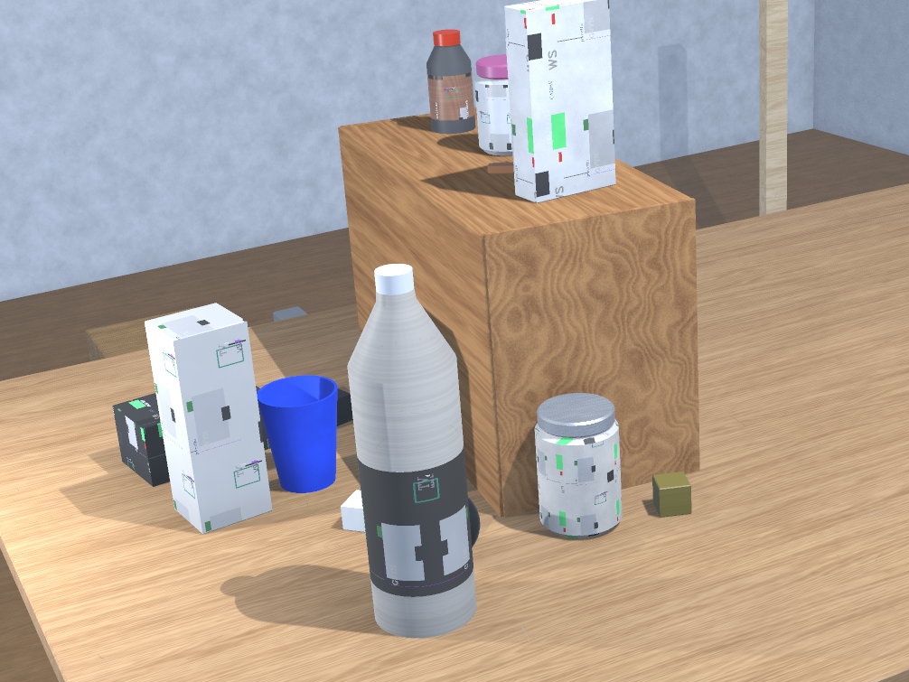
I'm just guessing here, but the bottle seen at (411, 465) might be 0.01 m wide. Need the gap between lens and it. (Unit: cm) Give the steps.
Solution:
Real size ≈ 8.6 cm
Edge pixels: (357, 456), (463, 444)
Size in pixels = sqrt((463 - 357)^2 + (456 - 444)^2) = 107 px
Focal length ≈ 1560 px
Depth = focal length * real size / size in pixels = 1560 * 8.6 / 107 = 125.4 cm
